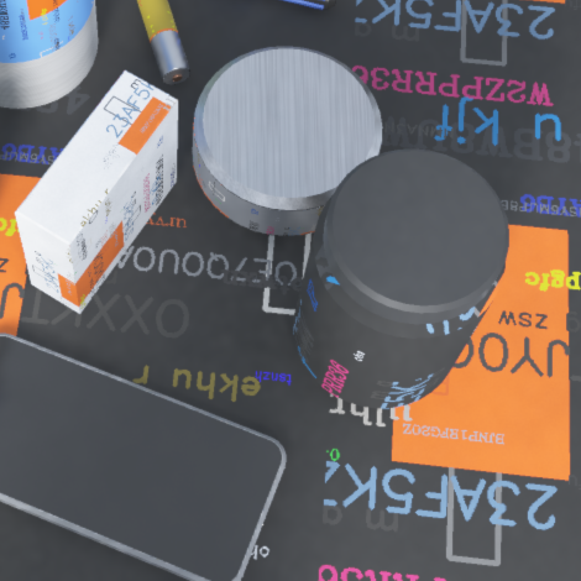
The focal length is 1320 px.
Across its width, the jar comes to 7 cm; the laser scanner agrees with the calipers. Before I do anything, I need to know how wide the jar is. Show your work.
True span ≈ 7.0 cm (from the question)
So the width is 7.0 cm.
